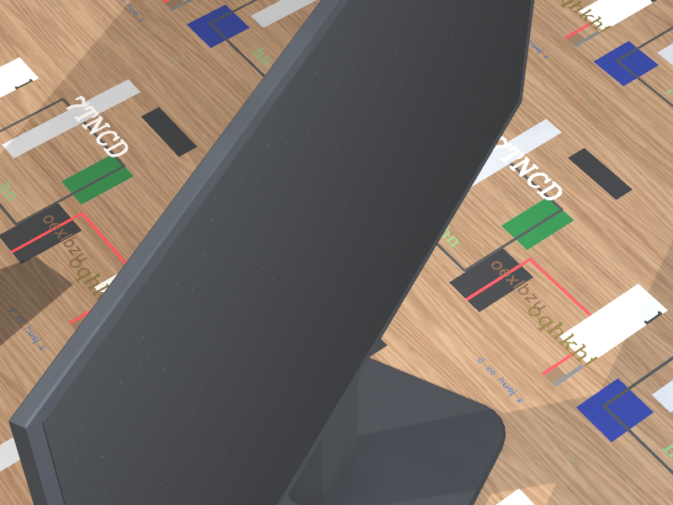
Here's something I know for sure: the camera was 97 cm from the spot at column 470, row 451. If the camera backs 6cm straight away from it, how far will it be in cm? 103cm
